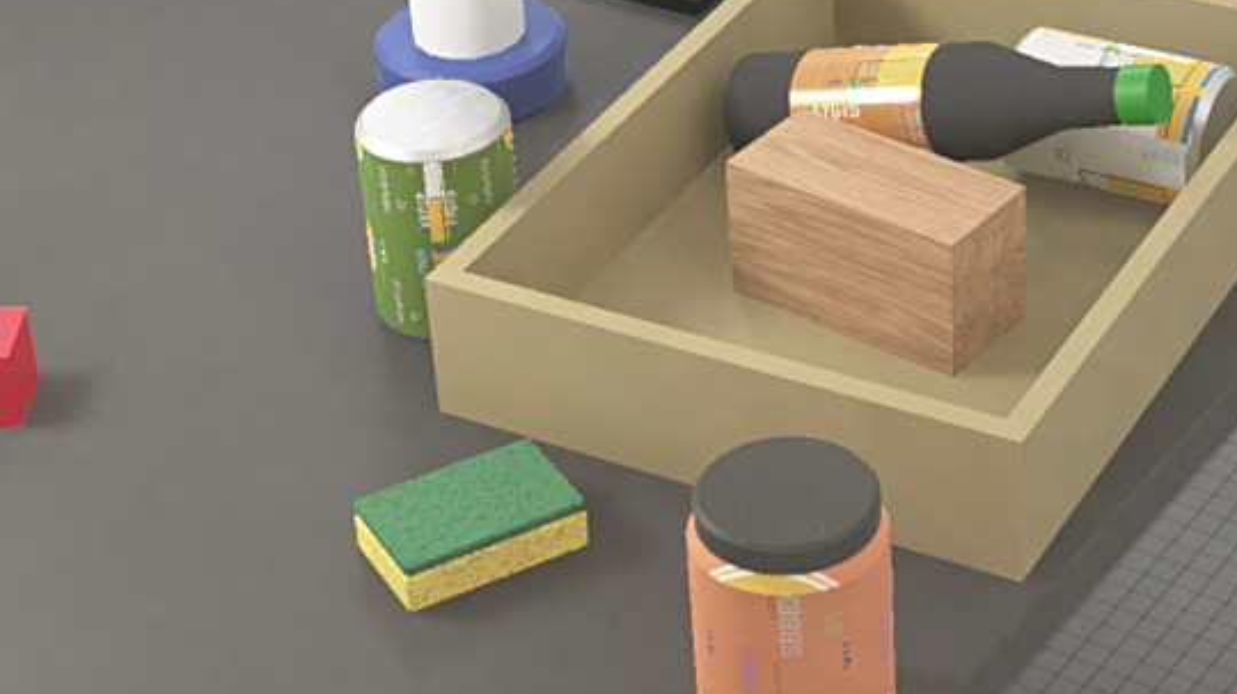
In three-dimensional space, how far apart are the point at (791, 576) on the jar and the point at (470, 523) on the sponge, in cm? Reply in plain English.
About 21 centimeters apart.
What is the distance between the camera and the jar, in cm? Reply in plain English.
Depth: 124 centimeters.
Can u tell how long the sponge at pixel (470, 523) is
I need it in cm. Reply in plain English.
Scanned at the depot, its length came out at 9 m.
About 9 centimeters, going by the photo. Is 9 m a typo?
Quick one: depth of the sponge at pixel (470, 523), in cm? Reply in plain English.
Maybe 141 centimeters.
